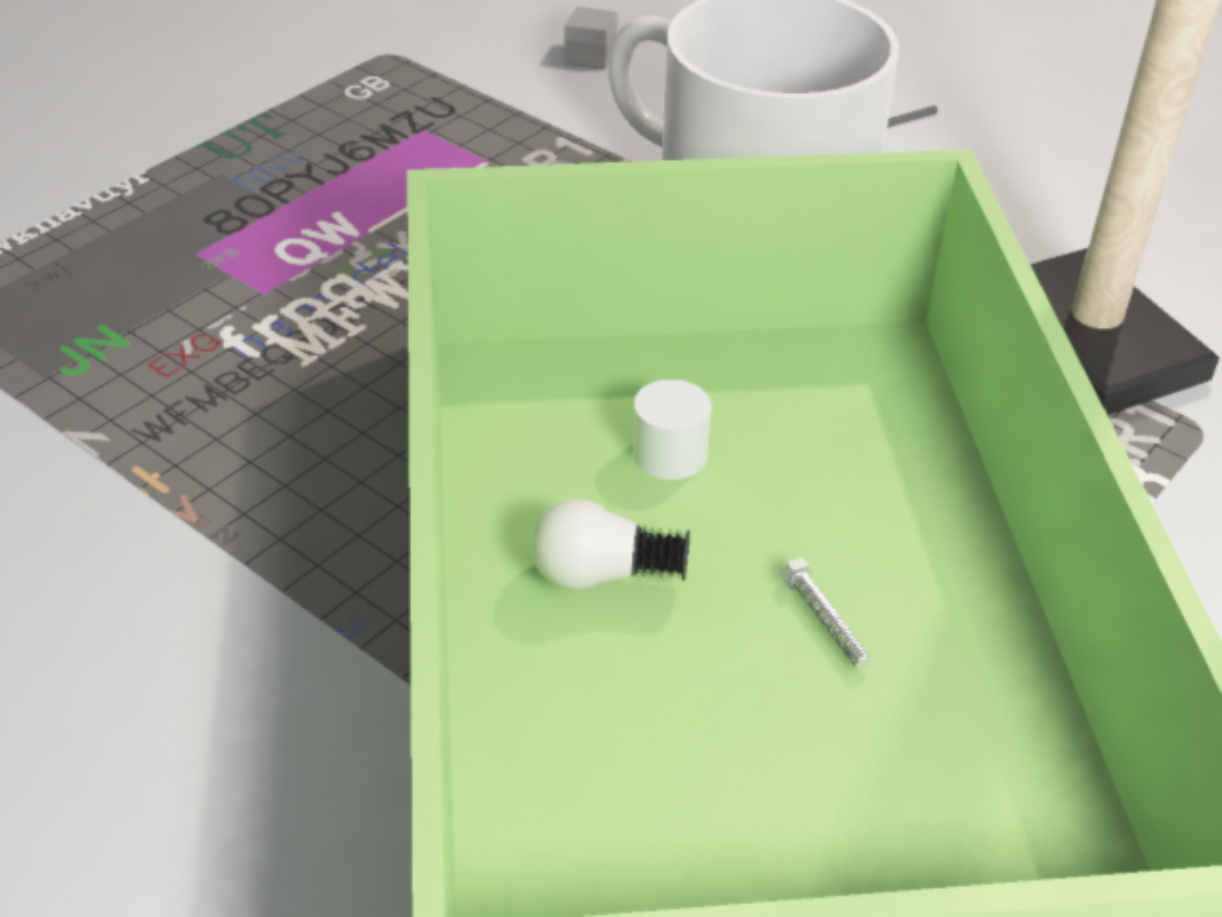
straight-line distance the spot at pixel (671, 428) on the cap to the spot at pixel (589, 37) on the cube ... 29.4 centimetres
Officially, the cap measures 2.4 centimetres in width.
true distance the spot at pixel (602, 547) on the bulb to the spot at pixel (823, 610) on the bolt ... 7 centimetres
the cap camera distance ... 50.7 centimetres
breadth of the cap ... 2.4 centimetres
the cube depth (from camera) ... 72.7 centimetres
